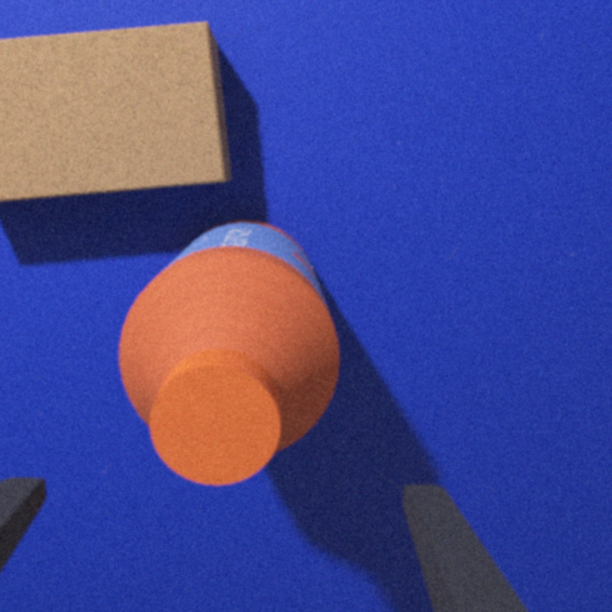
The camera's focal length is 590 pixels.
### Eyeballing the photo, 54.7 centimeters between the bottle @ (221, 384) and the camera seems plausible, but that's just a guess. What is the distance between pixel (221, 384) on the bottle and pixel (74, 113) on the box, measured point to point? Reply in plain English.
Roughly 14.9 centimeters.

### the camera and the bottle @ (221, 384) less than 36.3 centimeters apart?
yes

